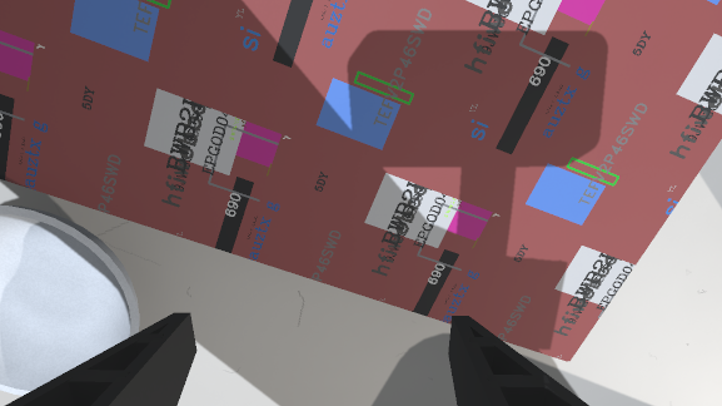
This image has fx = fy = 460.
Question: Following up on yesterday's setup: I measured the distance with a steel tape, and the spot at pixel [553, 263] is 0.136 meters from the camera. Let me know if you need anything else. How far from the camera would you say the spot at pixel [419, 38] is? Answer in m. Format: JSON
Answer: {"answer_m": 0.112}

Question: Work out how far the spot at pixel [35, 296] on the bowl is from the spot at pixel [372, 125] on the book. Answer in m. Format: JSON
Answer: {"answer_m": 0.12}

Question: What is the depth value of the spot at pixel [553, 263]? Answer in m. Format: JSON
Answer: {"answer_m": 0.136}

